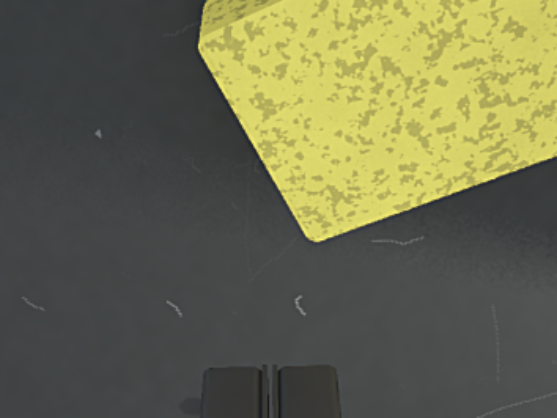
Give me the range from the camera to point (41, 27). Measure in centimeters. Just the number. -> 18.5
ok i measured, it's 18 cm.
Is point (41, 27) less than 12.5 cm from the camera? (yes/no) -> No.
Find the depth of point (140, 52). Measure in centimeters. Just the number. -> 18.5
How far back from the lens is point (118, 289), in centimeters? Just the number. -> 23.7
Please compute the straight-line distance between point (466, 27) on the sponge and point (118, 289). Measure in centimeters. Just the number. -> 14
